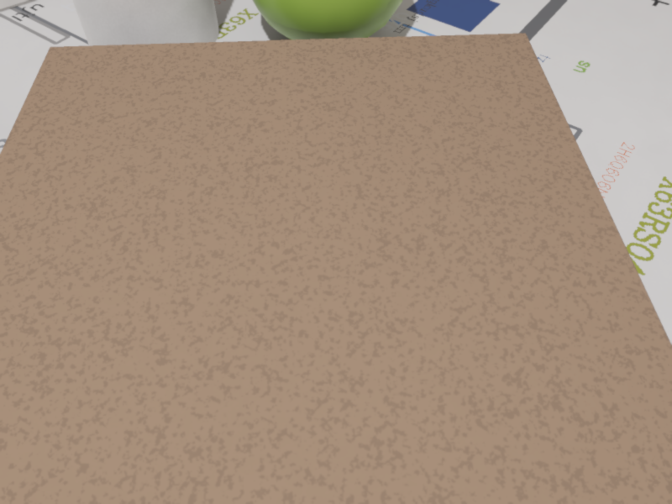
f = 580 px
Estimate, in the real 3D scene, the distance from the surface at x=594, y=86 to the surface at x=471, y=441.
Approx. 8.3 inches
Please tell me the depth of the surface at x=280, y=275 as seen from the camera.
Approx. 7 inches
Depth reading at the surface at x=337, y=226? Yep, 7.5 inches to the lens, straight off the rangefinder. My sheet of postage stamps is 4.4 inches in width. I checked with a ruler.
7.5 inches
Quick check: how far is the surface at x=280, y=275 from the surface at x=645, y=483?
Approx. 4.4 inches
